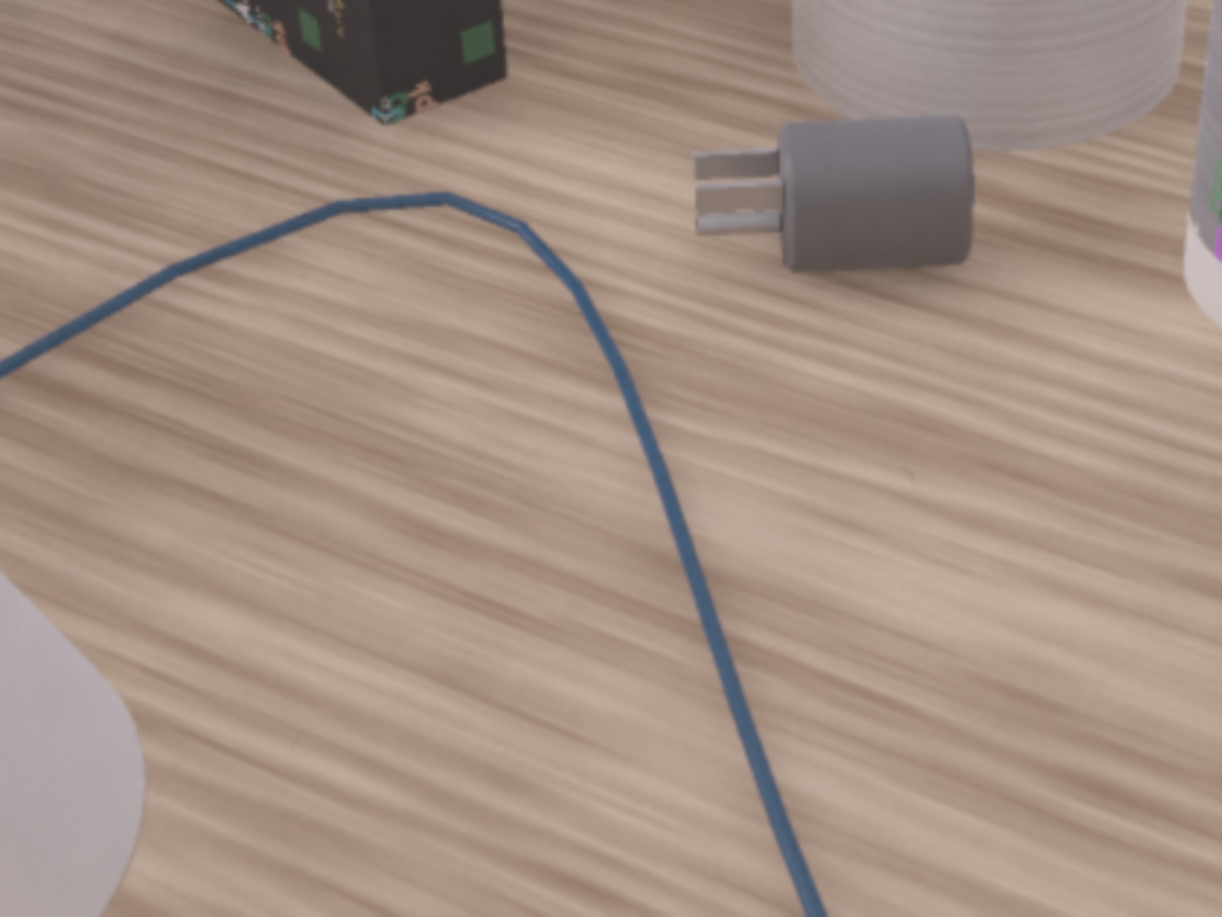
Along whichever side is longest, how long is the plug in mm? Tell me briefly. Around 57 mm, longest side.
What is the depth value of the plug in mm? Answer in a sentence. I'd say 473 mm.
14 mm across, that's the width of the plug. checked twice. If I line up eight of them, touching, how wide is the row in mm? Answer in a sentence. It works out to 112 mm.
